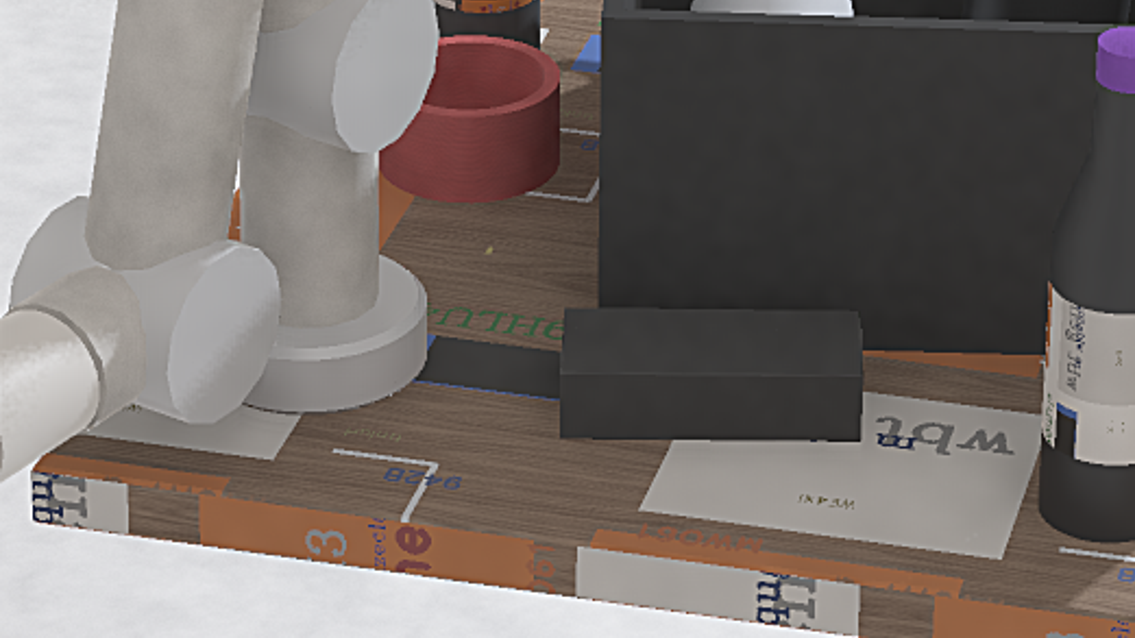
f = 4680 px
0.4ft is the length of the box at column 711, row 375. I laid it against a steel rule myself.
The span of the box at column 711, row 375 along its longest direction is 0.4ft.
